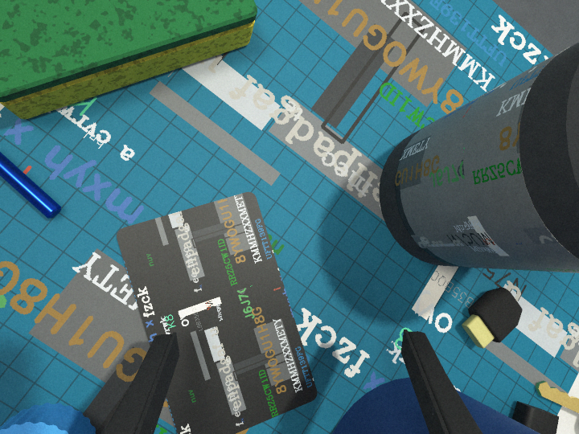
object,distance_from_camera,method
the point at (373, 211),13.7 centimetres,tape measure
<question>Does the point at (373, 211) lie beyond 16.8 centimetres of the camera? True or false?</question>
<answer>false</answer>
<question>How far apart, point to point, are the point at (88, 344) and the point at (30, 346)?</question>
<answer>1.4 centimetres</answer>
